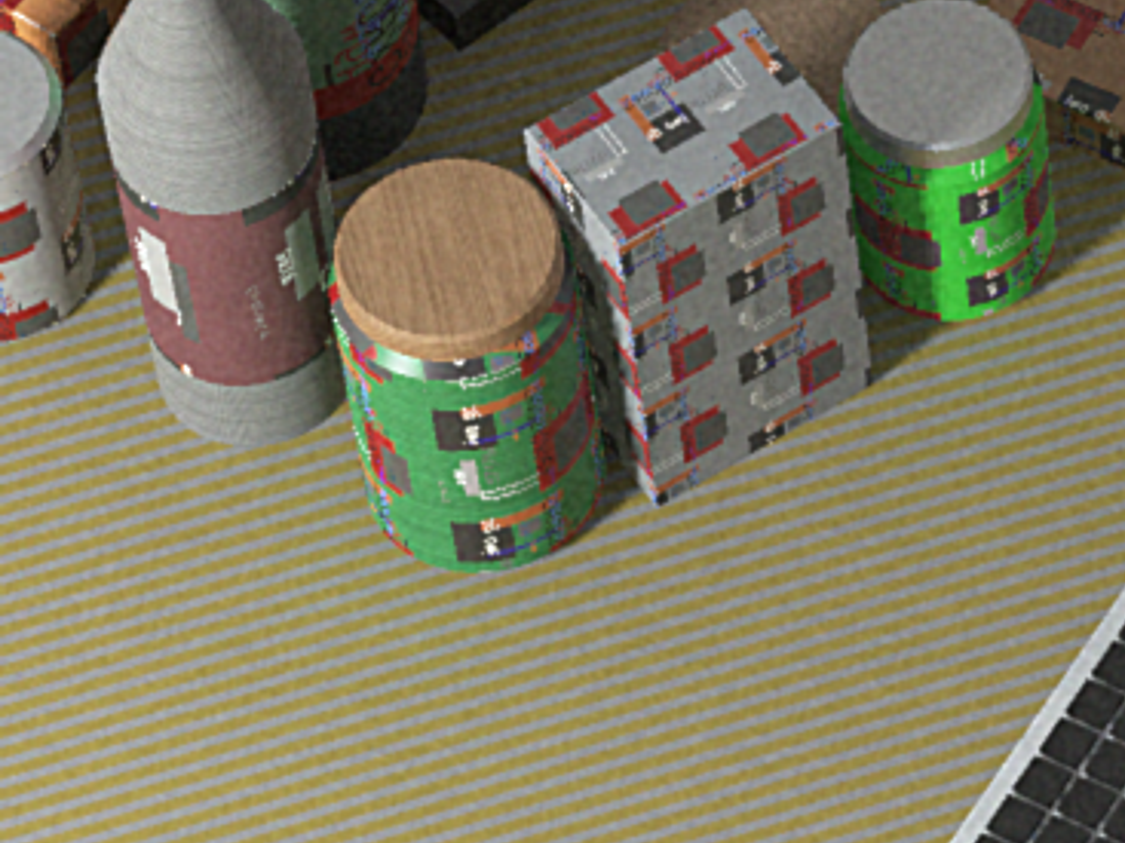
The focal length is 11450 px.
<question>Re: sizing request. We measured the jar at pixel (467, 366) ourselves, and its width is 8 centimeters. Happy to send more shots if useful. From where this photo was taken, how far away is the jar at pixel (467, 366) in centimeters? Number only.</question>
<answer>373</answer>
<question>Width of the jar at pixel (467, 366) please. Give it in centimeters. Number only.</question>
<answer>8</answer>
